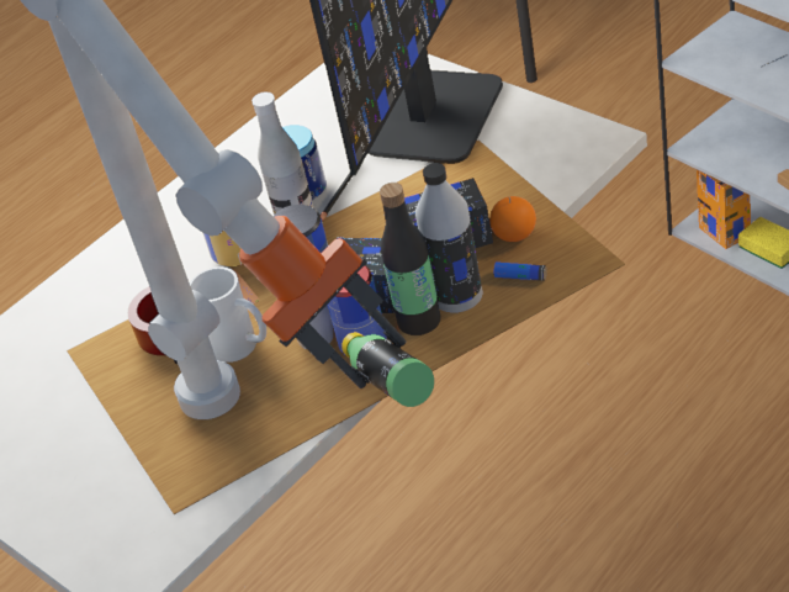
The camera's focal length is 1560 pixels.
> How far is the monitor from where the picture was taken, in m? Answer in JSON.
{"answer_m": 2.23}
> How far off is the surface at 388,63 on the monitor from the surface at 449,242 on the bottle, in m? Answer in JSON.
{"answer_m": 0.34}
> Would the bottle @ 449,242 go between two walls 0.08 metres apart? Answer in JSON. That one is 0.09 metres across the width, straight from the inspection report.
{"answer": false}
